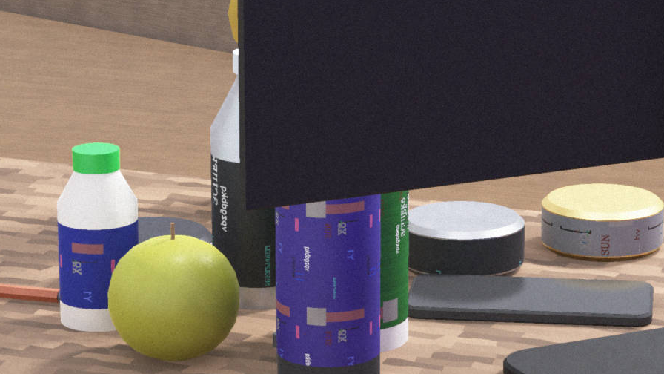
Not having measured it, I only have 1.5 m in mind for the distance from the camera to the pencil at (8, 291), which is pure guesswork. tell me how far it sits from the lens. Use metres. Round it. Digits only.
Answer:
1.8
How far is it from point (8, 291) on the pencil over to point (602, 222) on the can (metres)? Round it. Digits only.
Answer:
0.4
